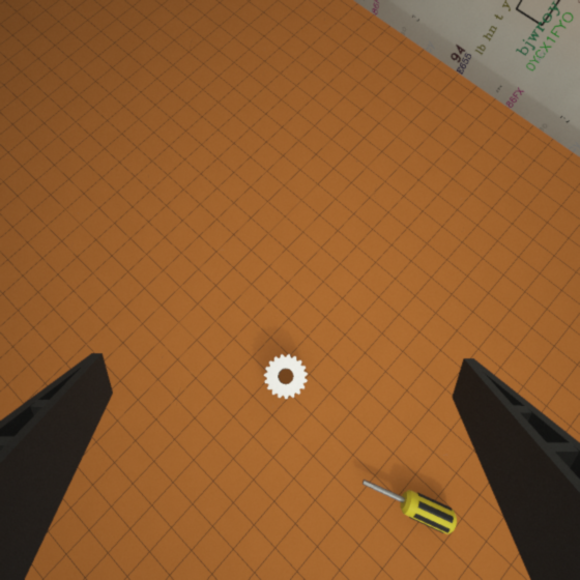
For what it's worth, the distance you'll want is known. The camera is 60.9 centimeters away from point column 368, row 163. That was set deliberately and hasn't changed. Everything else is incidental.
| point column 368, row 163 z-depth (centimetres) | 60.9 |
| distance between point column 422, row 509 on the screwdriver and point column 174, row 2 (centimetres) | 92.5 |
